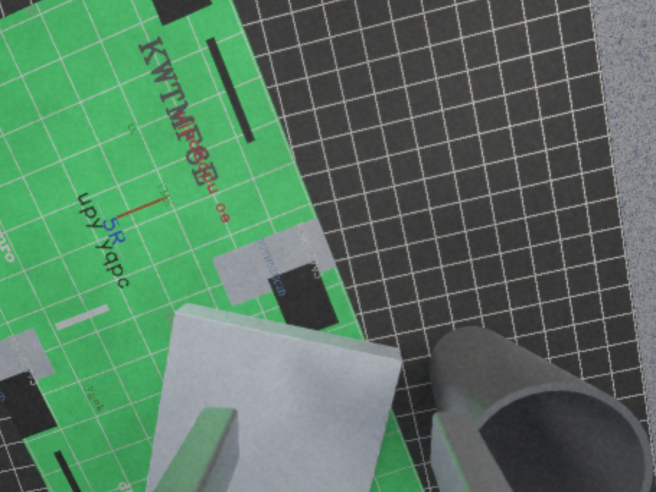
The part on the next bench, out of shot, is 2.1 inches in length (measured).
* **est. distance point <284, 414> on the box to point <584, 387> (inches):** 5.9
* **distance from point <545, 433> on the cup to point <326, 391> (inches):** 4.4
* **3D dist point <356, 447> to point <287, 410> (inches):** 1.8
